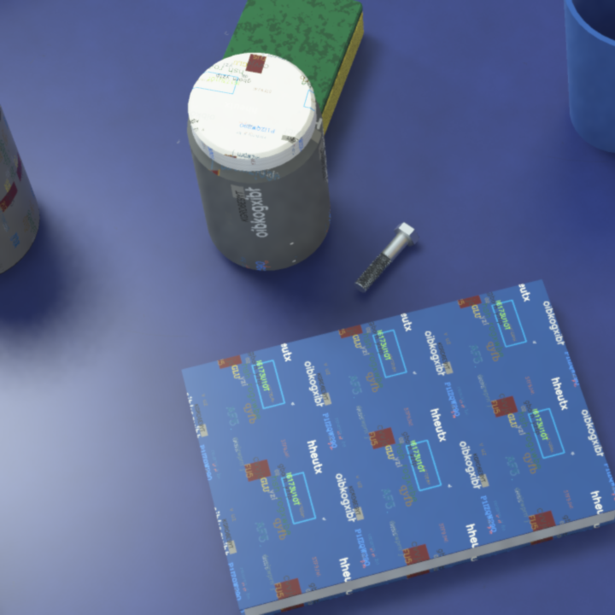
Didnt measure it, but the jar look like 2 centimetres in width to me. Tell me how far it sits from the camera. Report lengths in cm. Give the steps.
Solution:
Real size ~ 6.6 cm
Edge pixels: (196, 174), (324, 148)
Apparent size = sqrt((324 - 196)**2 + (174 - 148)**2) = 131 px
Focal length ~ 1780 px
Distance = focal length * real size / apparent size = 1780 * 6.6 / 131 = 89.7 cm
